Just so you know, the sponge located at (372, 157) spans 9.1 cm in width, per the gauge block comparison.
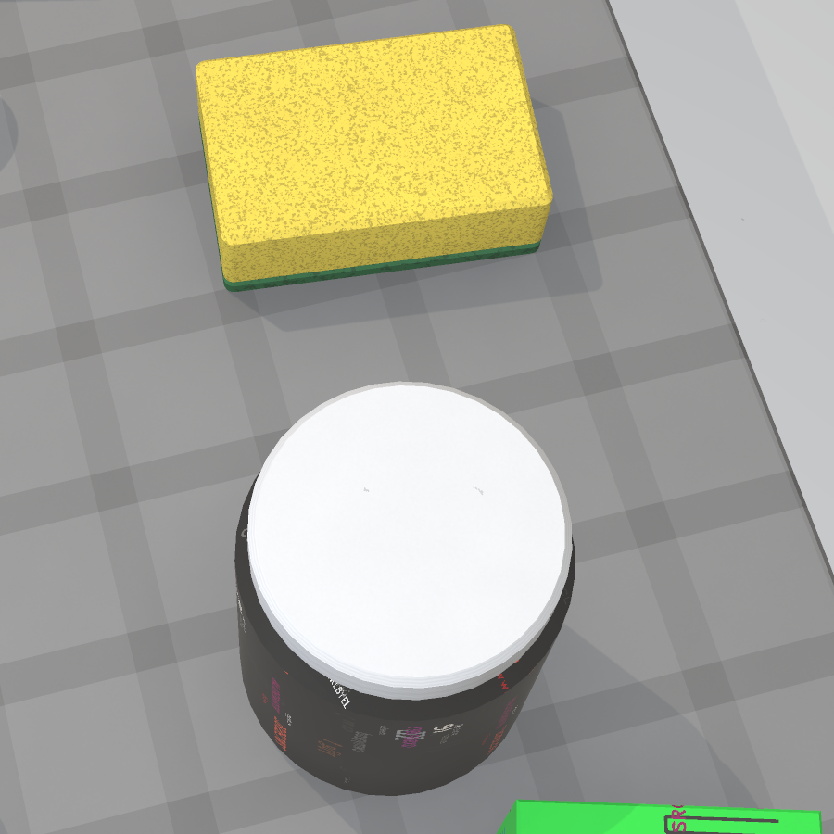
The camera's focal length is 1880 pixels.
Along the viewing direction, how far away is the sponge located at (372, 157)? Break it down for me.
True size = 9.1 cm (from the question)
Edges: (360, 42), (390, 270)
Size in pixels = sqrt((390 - 360)**2 + (270 - 42)**2) = 230 px
Depth = focal length * true size / size in pixels = 1880 * 9.1 / 230 = 74.4 cm
